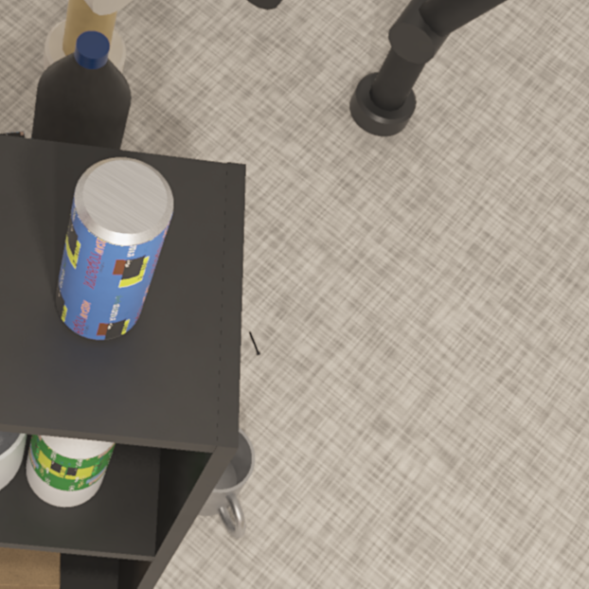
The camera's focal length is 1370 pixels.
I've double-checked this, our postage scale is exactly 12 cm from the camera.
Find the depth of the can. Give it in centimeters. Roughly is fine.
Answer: 72 cm
